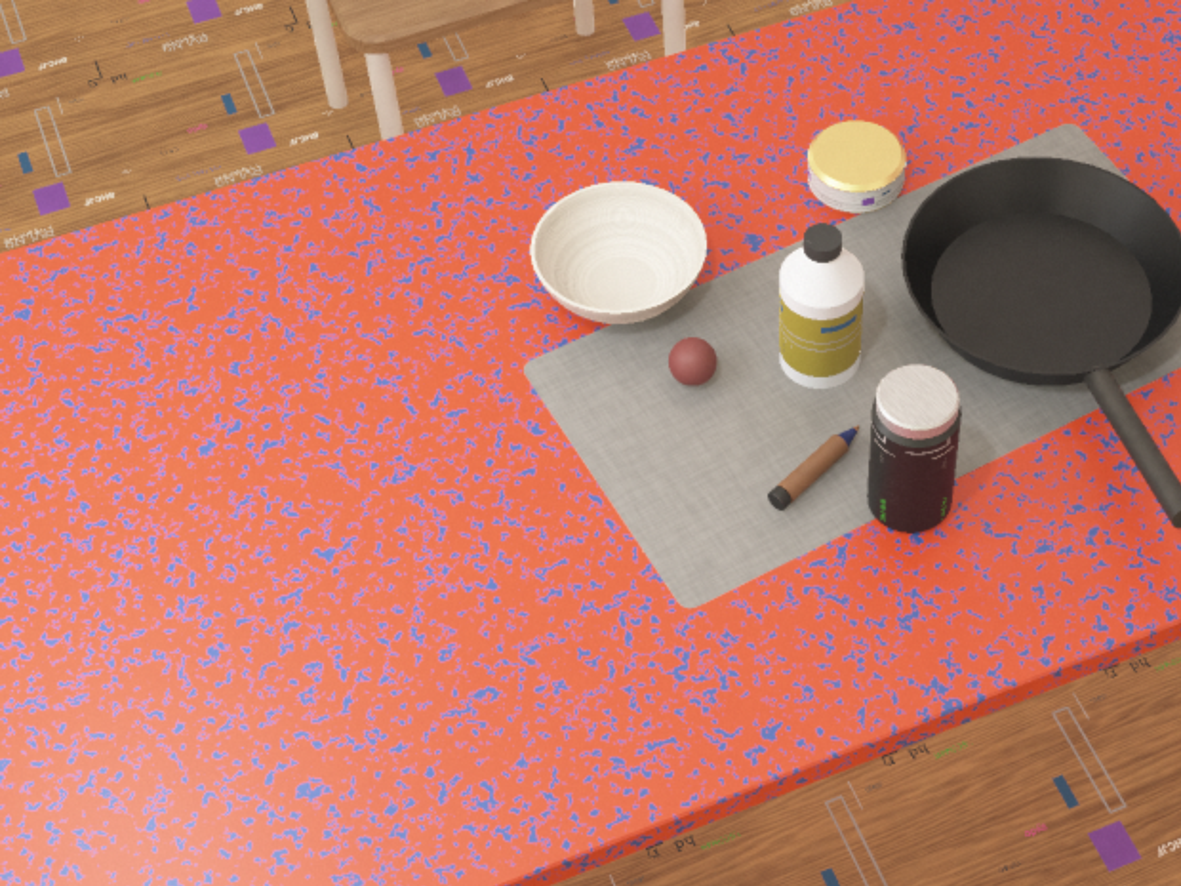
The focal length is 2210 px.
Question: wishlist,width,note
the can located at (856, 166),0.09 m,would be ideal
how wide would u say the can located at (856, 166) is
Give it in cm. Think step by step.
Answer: Distance ≈ 190.6 cm
Endpoints: (808, 166), (903, 166)
Size in the image = 903 - 808 = 95 px
Real size = distance * size in the image / focal length = 190.6 * 95 / 2210 = 8.2 cm
